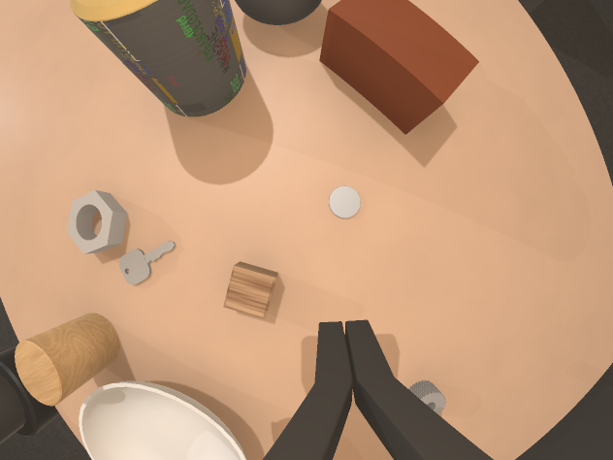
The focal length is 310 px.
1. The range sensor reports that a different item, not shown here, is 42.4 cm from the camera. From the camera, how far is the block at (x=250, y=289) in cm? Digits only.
17.1
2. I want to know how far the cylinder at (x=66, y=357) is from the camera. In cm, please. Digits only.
12.9
